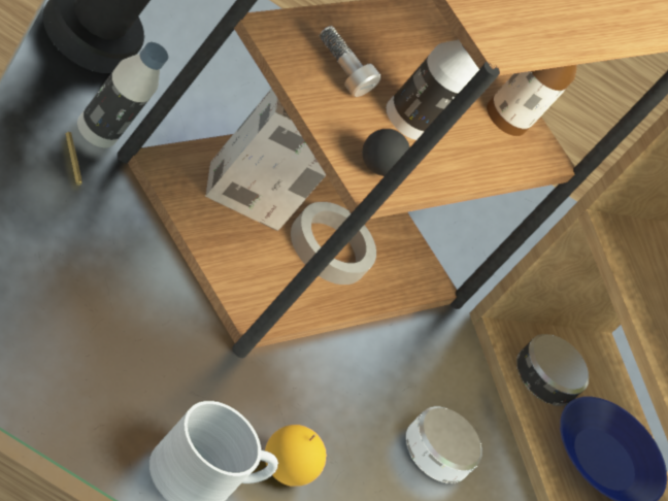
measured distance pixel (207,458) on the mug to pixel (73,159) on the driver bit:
0.4 meters
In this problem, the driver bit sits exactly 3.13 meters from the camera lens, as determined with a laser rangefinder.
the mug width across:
0.12 meters
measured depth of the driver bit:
3.13 meters
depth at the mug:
2.94 meters
